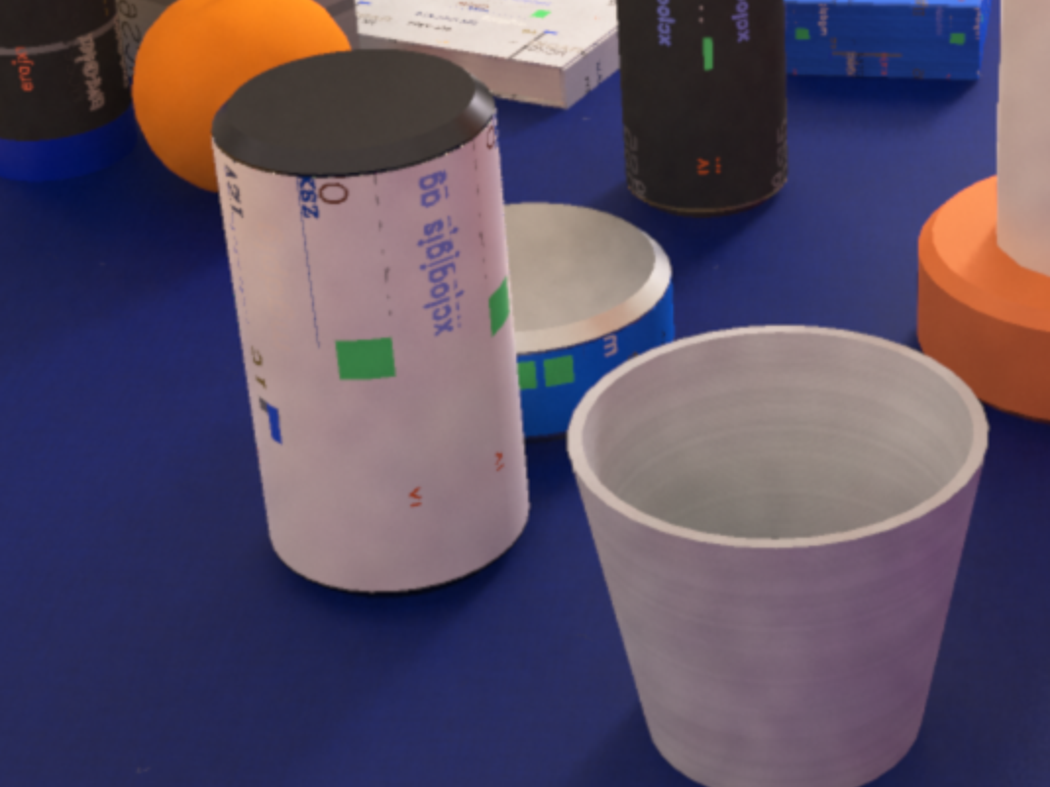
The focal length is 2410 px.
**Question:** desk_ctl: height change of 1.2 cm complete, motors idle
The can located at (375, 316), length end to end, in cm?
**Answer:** 13.3 cm

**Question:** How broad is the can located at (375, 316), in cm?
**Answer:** 6.4 cm

